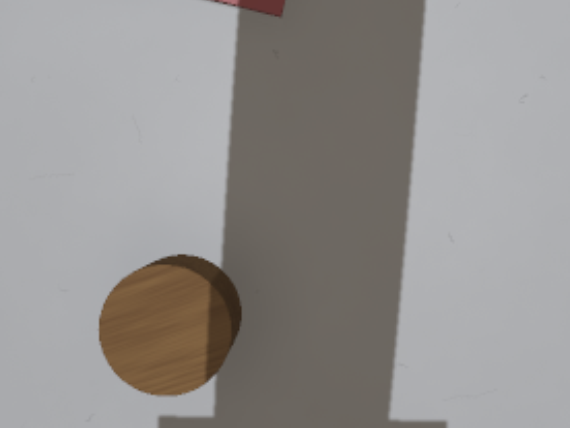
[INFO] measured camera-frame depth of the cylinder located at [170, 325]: 26.8 centimeters
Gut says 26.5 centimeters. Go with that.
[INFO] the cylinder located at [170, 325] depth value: 26.8 centimeters
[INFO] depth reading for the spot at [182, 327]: 26.7 centimeters
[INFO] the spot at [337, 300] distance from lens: 30 centimeters
